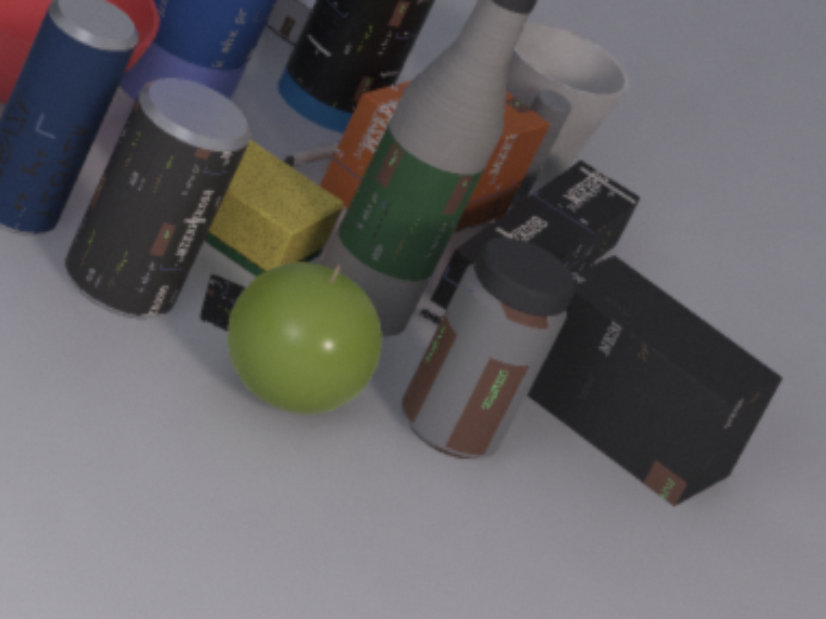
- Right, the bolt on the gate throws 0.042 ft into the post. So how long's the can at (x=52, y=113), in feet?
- Around 0.5 ft.
